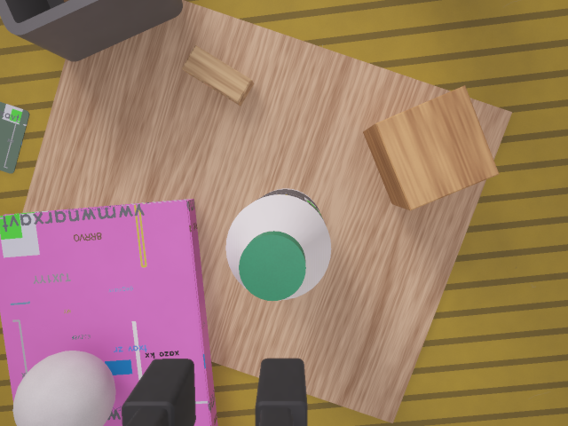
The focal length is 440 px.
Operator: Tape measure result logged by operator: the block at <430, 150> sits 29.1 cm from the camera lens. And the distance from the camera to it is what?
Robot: 29.1 cm.
